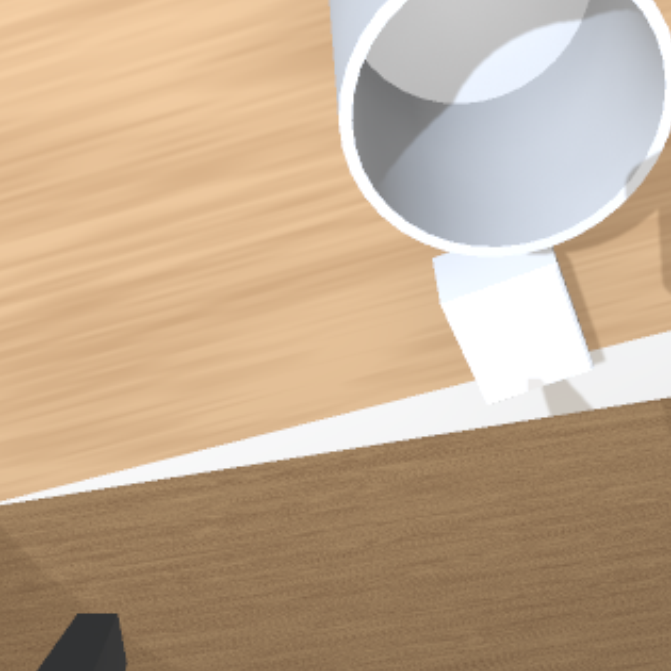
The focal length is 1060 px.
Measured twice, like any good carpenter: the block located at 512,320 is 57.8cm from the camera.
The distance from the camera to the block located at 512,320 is 57.8cm.
